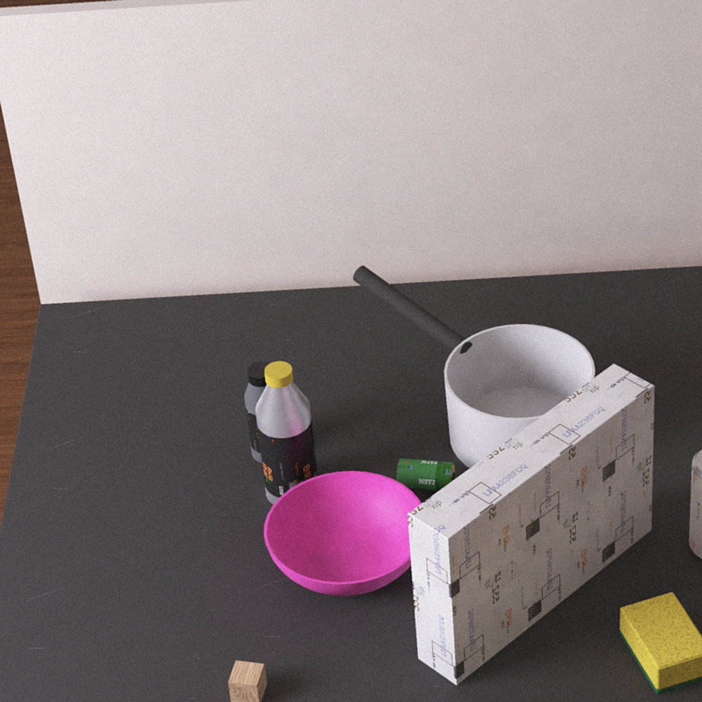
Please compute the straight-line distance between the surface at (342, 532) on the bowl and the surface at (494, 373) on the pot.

About 1 foot

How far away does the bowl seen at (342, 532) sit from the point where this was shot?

About 7.9 feet

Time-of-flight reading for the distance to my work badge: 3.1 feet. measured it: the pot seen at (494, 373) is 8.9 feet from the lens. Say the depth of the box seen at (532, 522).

About 7.6 feet

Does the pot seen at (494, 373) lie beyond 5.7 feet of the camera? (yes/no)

Yes

